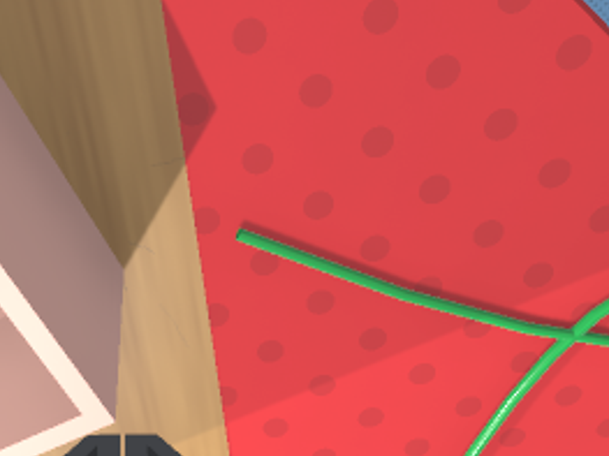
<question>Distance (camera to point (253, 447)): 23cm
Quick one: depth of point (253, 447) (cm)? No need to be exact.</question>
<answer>23cm</answer>
